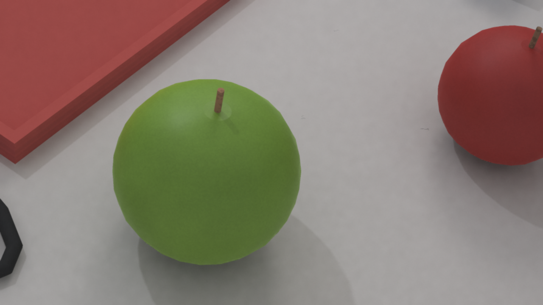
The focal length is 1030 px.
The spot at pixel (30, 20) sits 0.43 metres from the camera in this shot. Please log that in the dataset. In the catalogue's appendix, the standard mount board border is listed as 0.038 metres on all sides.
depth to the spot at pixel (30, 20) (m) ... 0.43
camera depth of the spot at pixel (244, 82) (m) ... 0.429
